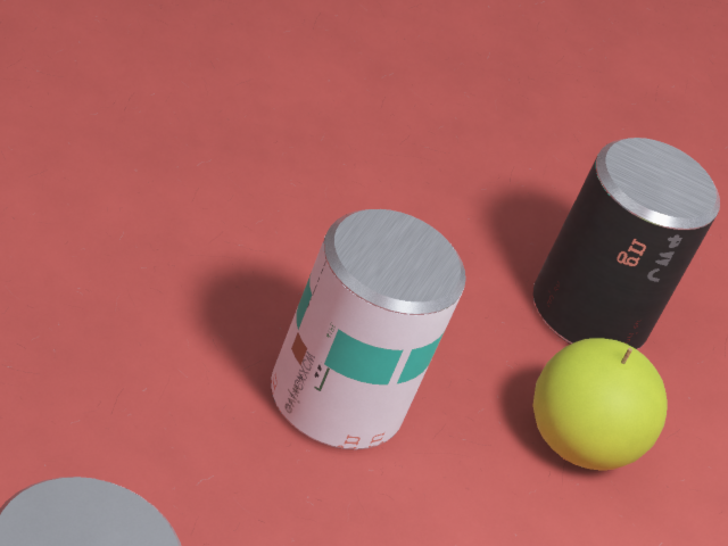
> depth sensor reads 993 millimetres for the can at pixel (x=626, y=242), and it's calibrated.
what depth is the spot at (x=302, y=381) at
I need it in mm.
The depth is 922 millimetres.
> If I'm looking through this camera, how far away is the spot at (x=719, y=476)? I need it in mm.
1007 millimetres from the camera.
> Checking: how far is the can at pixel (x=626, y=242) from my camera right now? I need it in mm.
The camera is 993 millimetres from the can at pixel (x=626, y=242).
